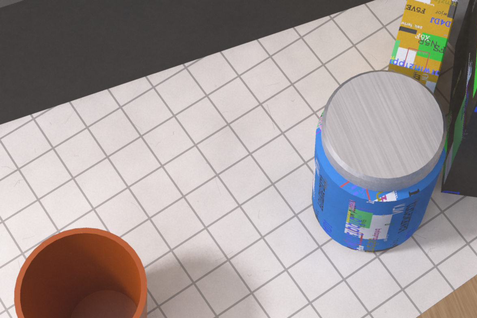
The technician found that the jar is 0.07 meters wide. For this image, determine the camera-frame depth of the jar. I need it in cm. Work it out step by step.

Real span = 7.0 cm (from the question)
Edges: (314, 157), (442, 165)
Span in pixels = sqrt((442 - 314)^2 + (165 - 157)^2) = 128 px
Focal length ≈ 1010 px
Distance = focal length * real span / span in pixels = 1010 * 7.0 / 128 = 55.2 cm
